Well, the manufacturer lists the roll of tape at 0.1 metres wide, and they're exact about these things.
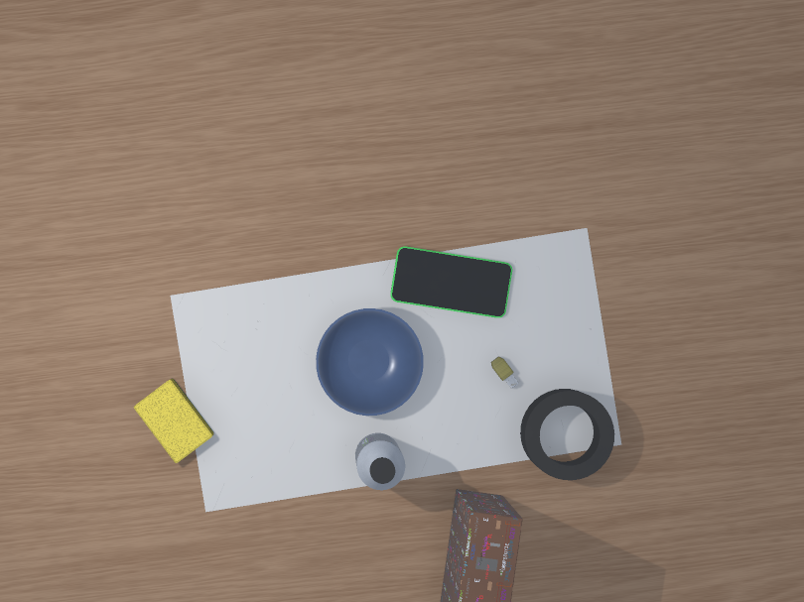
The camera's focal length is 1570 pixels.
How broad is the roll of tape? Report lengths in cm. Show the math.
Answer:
Physical size = 10.0 cm (from the question)
No estimate is needed, so the answer is 10.0 cm.
